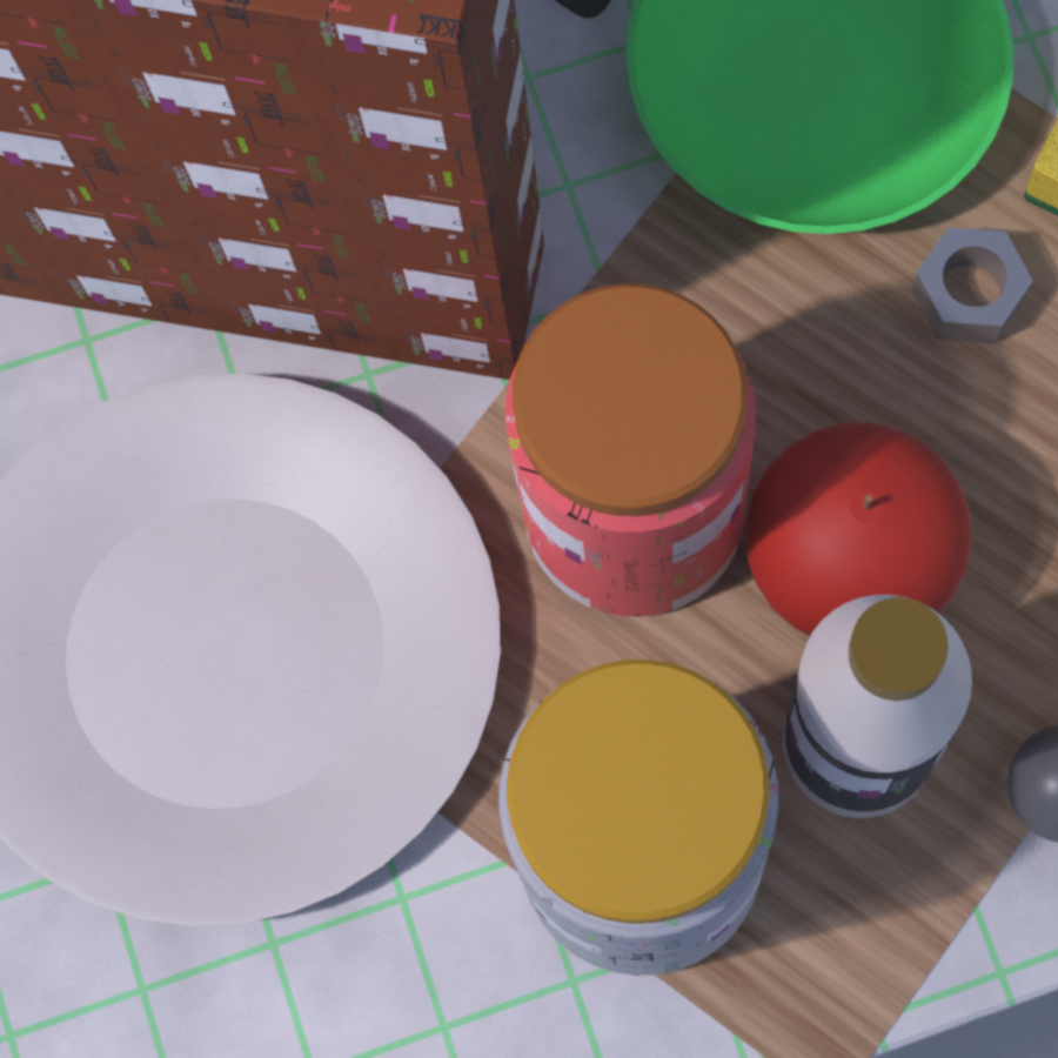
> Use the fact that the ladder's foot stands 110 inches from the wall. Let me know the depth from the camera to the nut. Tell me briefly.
It's about 38 inches away.
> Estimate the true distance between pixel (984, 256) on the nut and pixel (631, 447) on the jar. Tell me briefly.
8.8 inches
